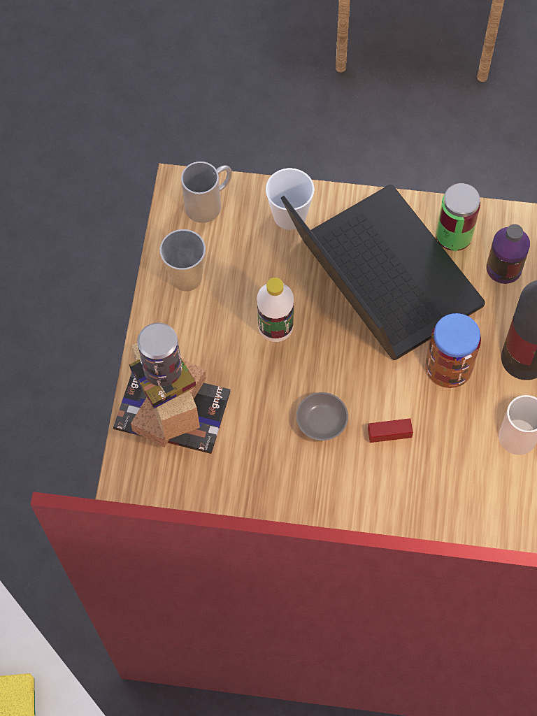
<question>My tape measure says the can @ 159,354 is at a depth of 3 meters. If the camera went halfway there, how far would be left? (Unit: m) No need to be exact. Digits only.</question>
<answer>1.5</answer>
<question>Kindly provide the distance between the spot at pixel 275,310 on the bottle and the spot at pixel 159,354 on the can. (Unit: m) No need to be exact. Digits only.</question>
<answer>0.4</answer>
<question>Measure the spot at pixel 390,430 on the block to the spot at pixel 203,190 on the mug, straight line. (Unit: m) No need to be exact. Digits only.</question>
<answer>0.8</answer>
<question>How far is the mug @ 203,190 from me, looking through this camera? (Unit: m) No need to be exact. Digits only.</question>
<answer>3.6</answer>
